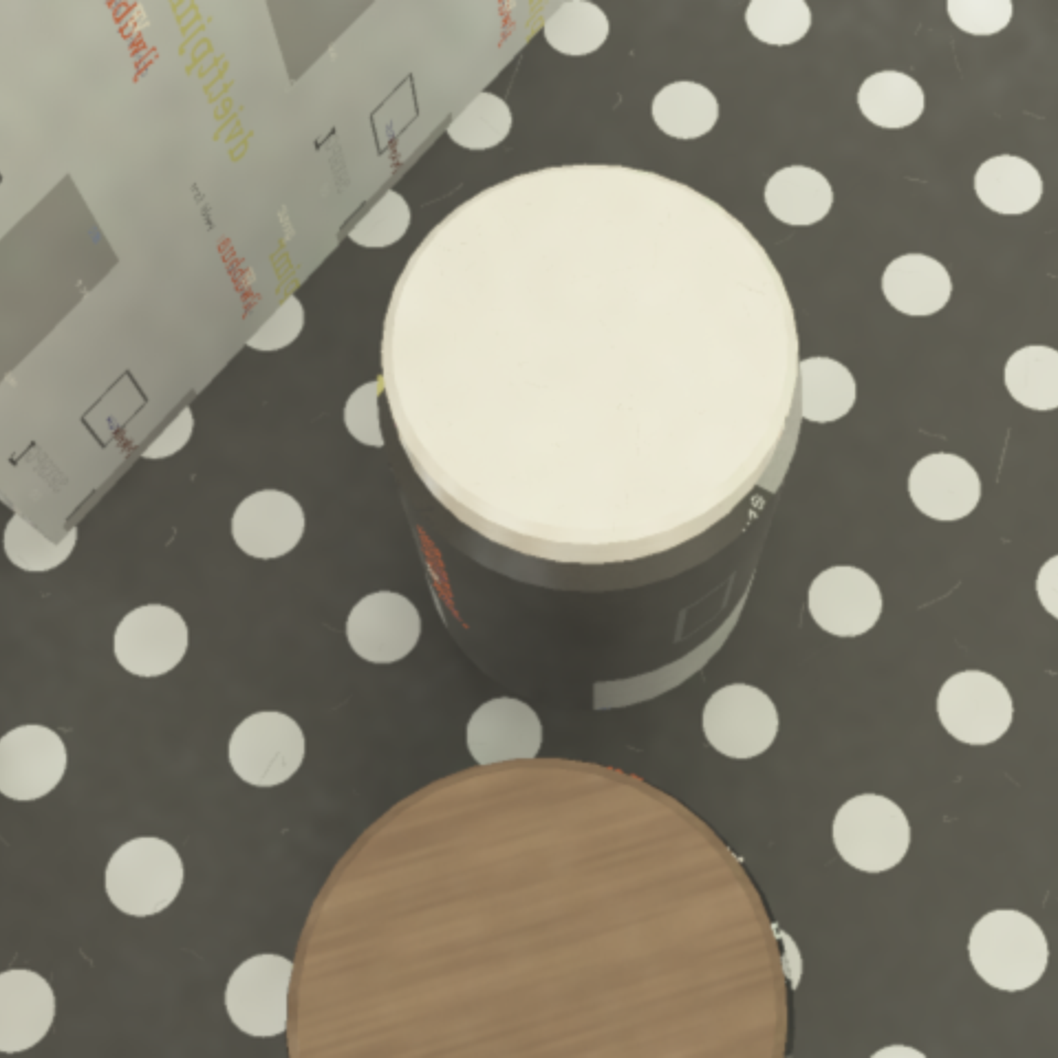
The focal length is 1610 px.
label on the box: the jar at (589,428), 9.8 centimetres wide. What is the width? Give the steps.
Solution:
Actual span ~ 9.8 cm, as given
There's nothing to calculate: the width is 9.8 cm.
